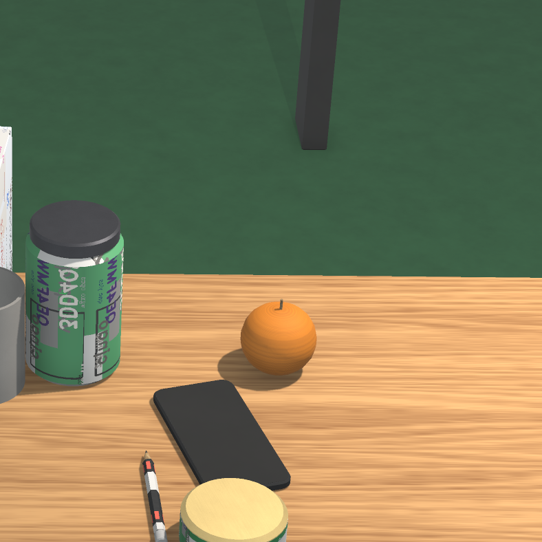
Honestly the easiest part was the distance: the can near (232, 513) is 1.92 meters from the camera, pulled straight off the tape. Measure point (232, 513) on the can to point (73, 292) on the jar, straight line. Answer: I get 0.33 meters.
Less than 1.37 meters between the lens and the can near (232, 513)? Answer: No.
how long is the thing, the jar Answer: It's 0.21 meters long.
